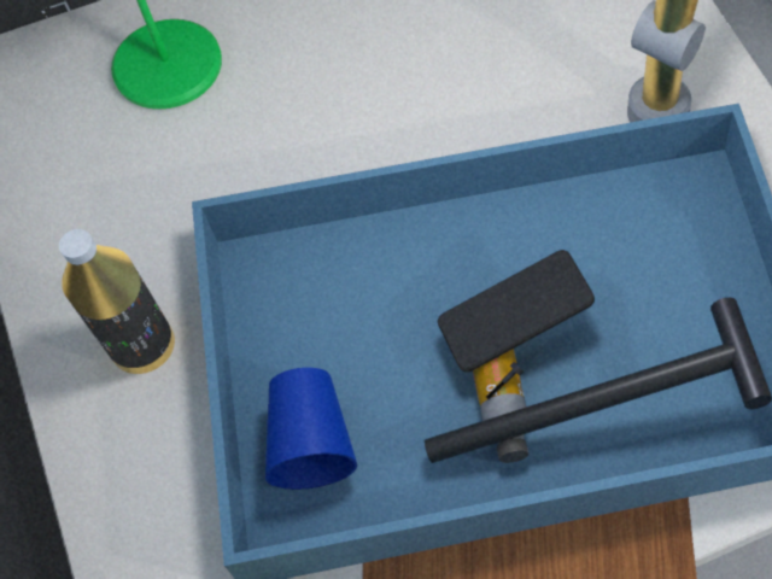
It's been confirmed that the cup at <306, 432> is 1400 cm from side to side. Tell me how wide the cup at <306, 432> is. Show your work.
1400 cm can't be right, so I'll go by the picture.
Distance from the camera ≈ 118.6 cm
Edge pixels: (267, 428), (346, 428)
Size in the image = 346 - 267 = 79 px
Focal length ≈ 1230 px
True size = distance from the camera * size in the image / focal length = 118.6 * 79 / 1230 = 7.6 cm
